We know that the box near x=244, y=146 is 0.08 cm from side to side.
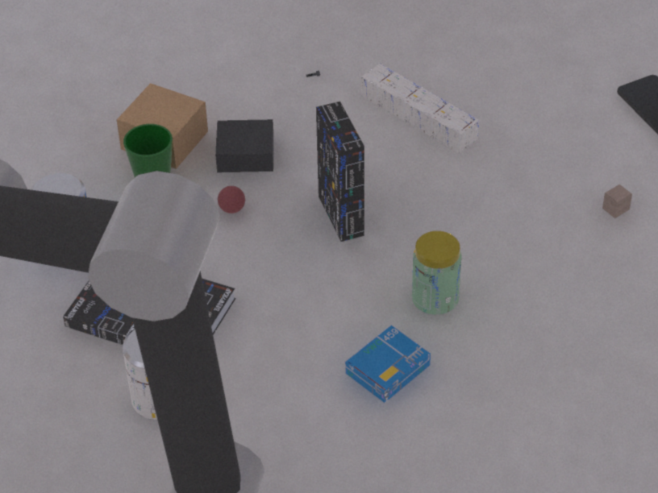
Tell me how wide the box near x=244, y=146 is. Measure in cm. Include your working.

0.08 cm can't be right, so I'll go by the picture.
Depth ~ 226.6 cm
Endpoints: (216, 145), (273, 145)
Span in the image = 273 - 216 = 57 px
Focal length ~ 1550 px
Physical span = depth * span in the image / focal length = 226.6 * 57 / 1550 = 8.3 cm
